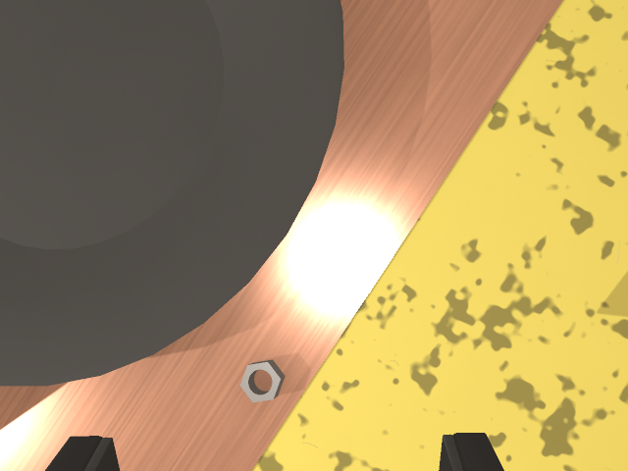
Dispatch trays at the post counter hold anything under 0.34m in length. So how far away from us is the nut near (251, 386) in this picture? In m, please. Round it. 0.18m
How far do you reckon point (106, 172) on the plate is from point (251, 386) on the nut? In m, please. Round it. 0.1m
